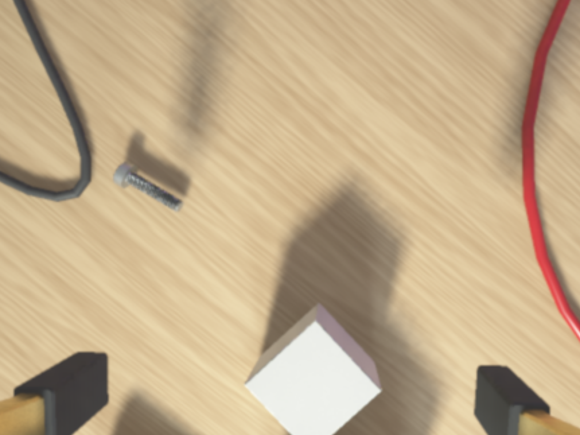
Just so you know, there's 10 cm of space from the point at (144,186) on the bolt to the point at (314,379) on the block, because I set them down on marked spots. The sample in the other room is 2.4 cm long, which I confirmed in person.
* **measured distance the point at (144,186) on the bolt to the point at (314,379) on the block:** 10 cm
